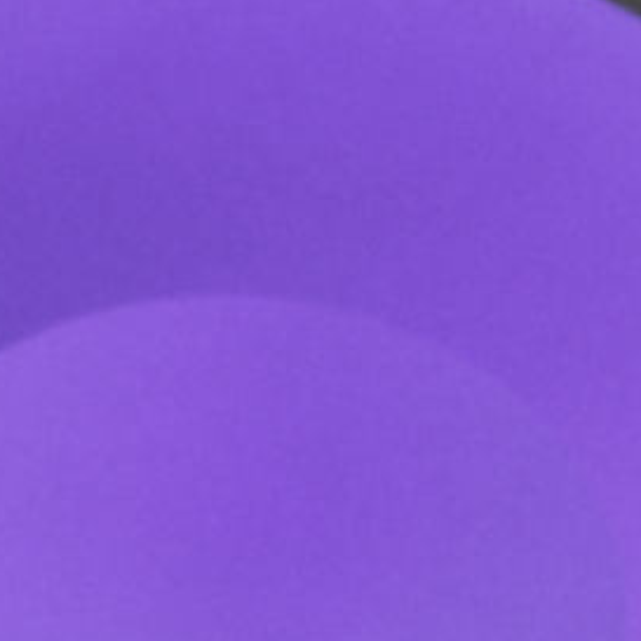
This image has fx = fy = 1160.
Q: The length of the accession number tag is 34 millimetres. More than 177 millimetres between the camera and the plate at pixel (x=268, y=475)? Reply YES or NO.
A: NO
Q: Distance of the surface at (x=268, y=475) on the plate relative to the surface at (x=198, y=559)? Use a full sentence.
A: From the surface at (x=268, y=475) on the plate to the surface at (x=198, y=559) it is 13 millimetres.
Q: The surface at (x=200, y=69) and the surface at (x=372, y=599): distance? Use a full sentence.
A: A straight line from the surface at (x=200, y=69) to the surface at (x=372, y=599) would be 63 millimetres long.
